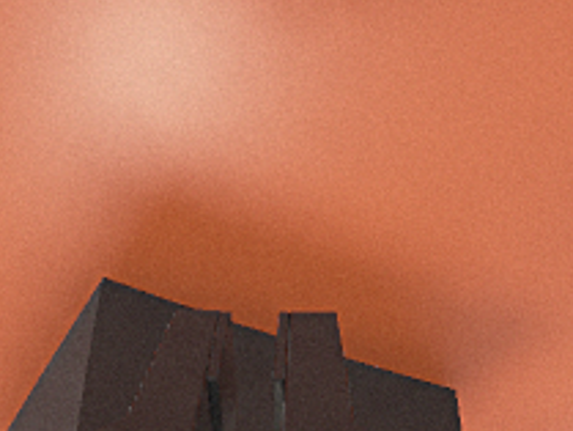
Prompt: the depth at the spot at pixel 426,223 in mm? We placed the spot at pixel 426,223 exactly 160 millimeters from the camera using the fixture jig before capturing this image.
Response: 160 millimeters.

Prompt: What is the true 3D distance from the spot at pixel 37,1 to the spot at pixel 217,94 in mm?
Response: 37 millimeters.

